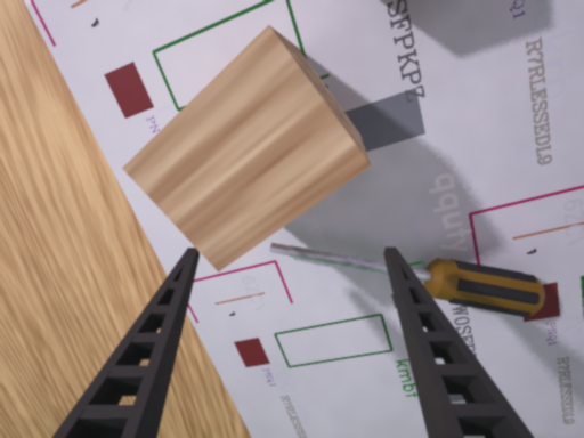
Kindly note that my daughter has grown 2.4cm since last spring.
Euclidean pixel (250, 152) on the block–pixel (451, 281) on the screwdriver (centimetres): 11.2
